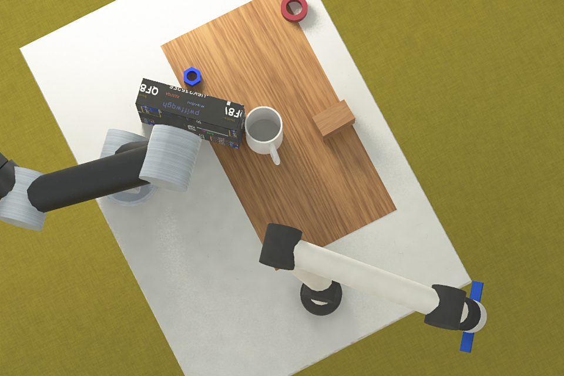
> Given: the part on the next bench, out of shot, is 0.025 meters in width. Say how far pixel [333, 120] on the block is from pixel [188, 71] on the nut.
0.3 meters
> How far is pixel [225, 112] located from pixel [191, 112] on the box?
0.06 meters
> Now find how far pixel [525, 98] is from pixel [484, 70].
0.11 meters
